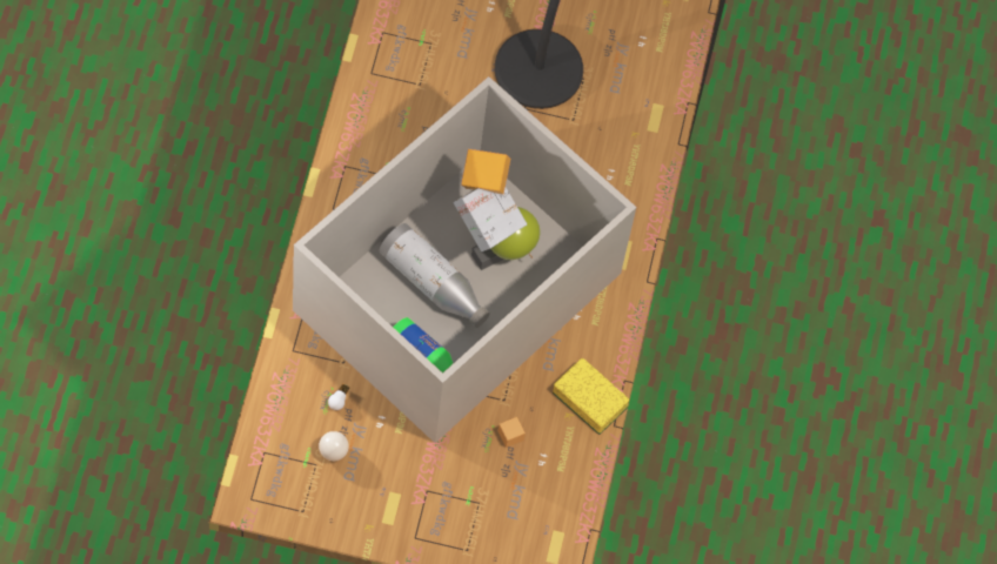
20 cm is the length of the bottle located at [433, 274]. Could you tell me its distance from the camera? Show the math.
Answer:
Actual span ~ 20.0 cm (your figure)
Edge pixels: (389, 234), (484, 321)
Span in pixels = sqrt((484 - 389)**2 + (321 - 234)**2) = 129 px
Focal length ~ 3130 px
Distance from the camera = focal length * actual span / span in pixels = 3130 * 20.0 / 129 = 485.3 cm
